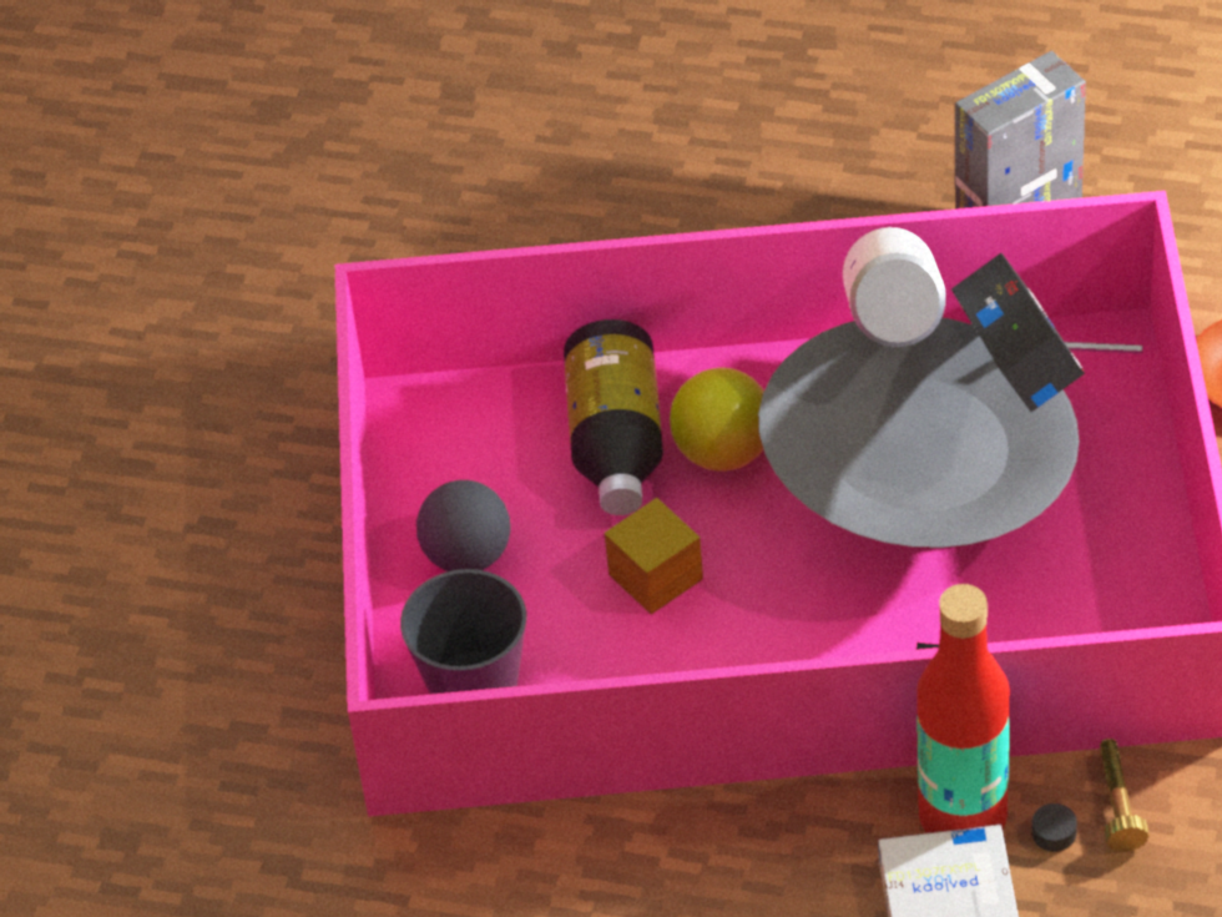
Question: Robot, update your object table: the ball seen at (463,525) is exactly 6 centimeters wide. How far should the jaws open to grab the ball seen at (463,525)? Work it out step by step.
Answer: Real size ≈ 6.0 cm (as stated)
So the width is 6.0 cm.
